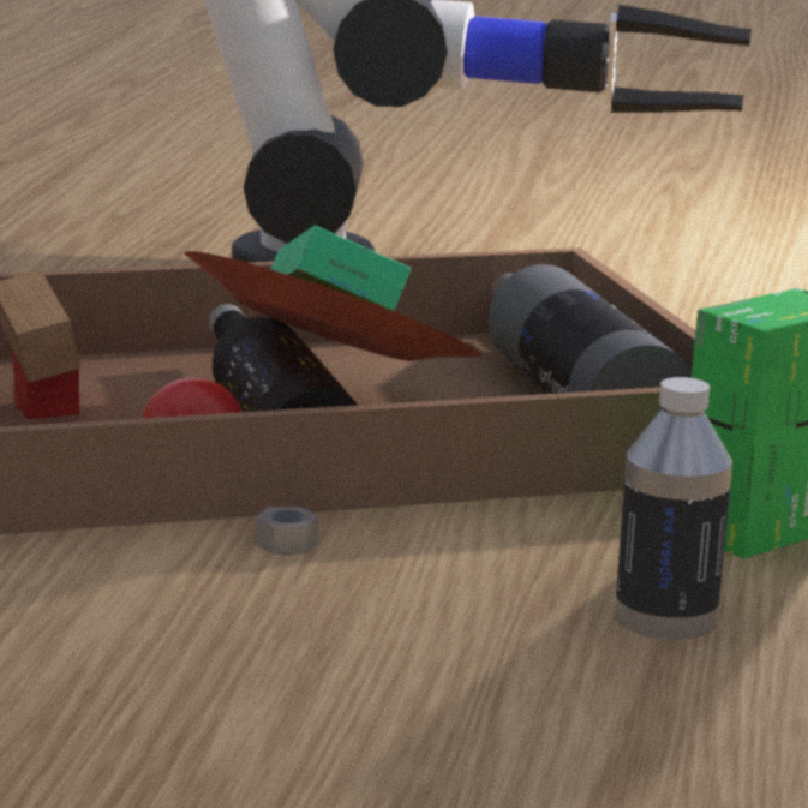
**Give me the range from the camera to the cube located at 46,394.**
1.89 m

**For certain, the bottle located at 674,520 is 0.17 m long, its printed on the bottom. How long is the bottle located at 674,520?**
0.17 m

